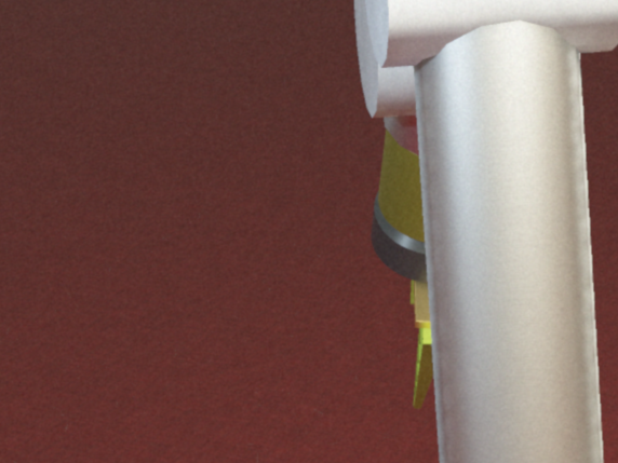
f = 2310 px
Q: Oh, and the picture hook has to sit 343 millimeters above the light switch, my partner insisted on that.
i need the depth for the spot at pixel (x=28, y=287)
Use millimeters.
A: approx. 2563 millimeters
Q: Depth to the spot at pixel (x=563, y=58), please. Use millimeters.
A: approx. 999 millimeters
